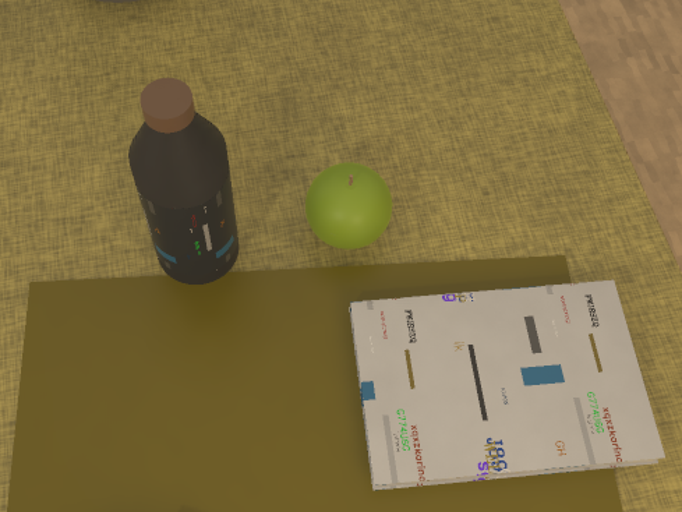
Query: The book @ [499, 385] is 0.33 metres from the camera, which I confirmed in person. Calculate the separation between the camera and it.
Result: 0.33 metres
